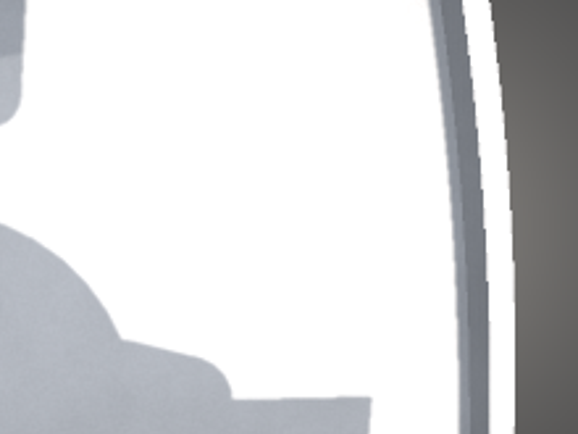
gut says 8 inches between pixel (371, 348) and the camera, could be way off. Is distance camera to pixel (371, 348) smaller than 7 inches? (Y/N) Y
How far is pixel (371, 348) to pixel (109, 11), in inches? 3 inches
